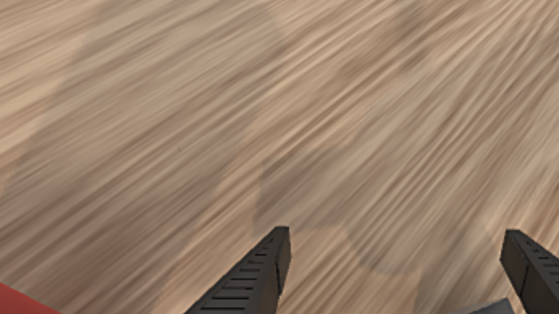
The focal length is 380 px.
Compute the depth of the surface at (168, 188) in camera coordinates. Measured from the camera, the surface at (168, 188) is 17.5 centimeters away.
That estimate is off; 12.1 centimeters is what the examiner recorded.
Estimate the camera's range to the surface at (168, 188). The distance between the lens and the surface at (168, 188) is 12.1 centimeters.
